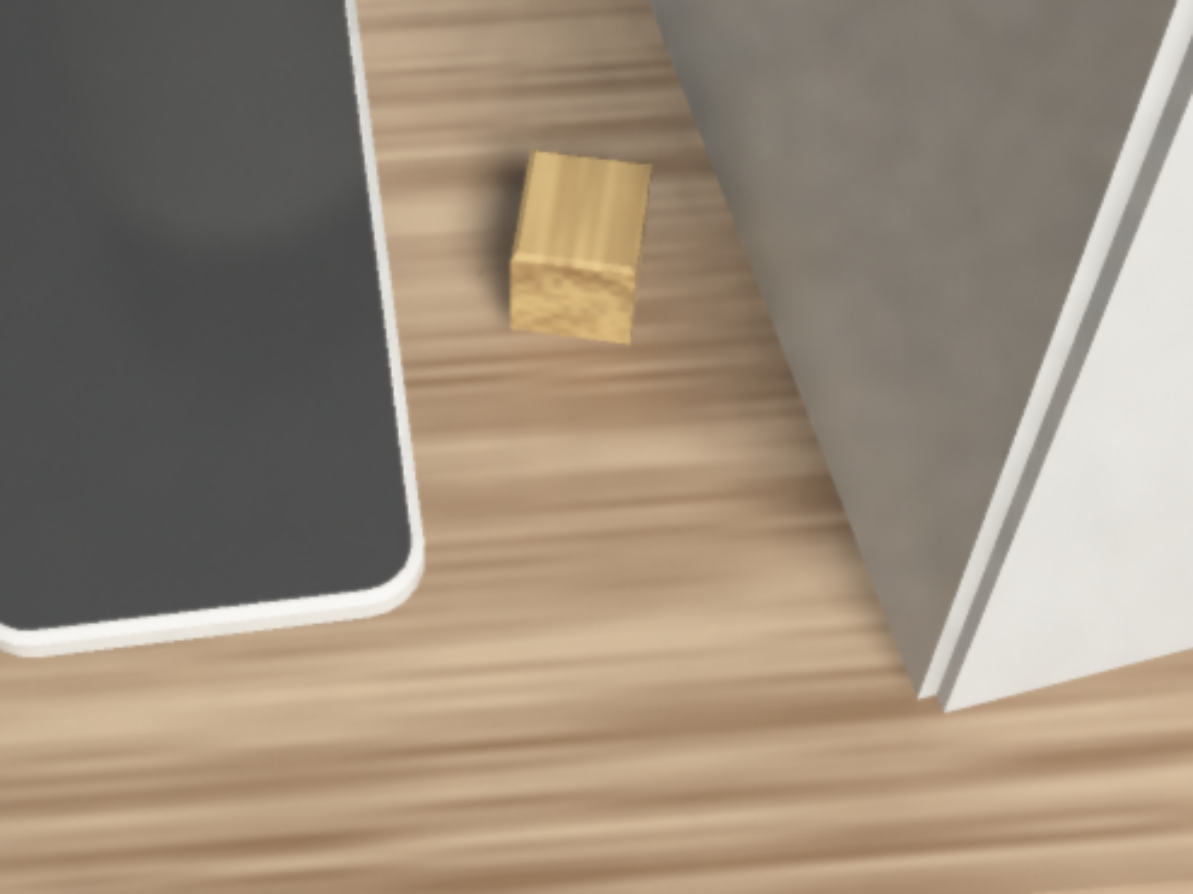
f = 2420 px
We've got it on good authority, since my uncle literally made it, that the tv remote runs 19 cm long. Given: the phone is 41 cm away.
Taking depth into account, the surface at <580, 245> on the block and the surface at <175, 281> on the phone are 7 cm apart.
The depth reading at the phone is 41 cm.
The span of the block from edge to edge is 2 cm.
